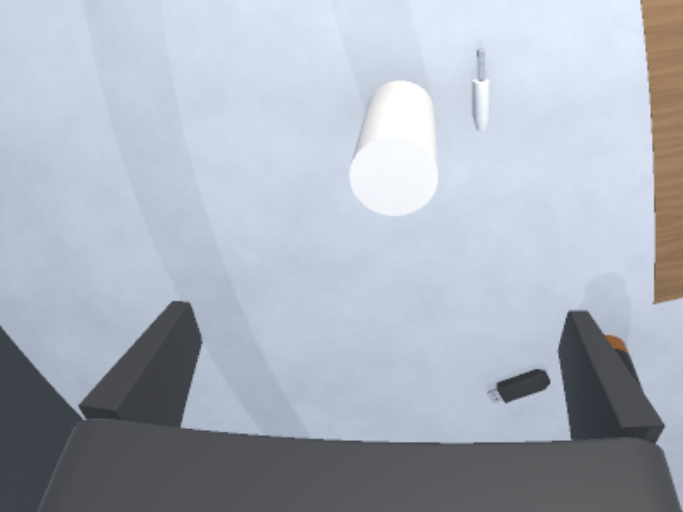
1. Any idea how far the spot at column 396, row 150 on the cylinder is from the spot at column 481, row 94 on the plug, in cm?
8.6 cm
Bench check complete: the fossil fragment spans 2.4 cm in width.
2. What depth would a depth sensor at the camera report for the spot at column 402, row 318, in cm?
39.2 cm
